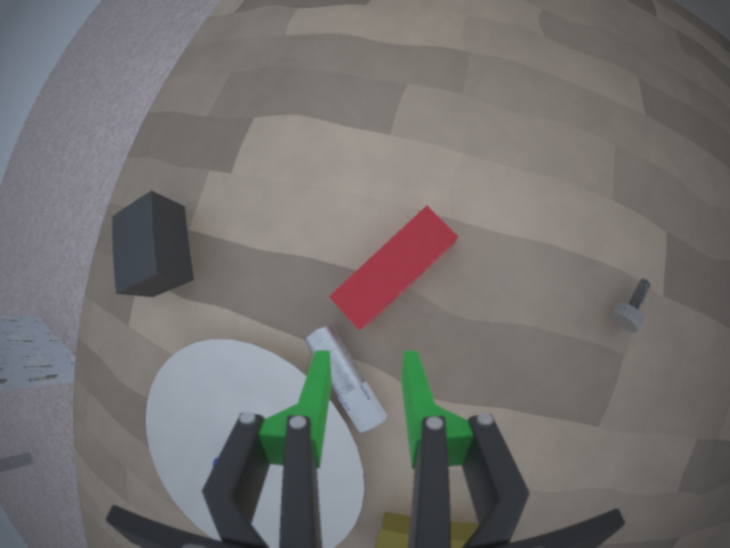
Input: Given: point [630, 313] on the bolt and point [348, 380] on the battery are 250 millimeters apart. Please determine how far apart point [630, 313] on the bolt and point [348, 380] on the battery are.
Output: 250 millimeters.
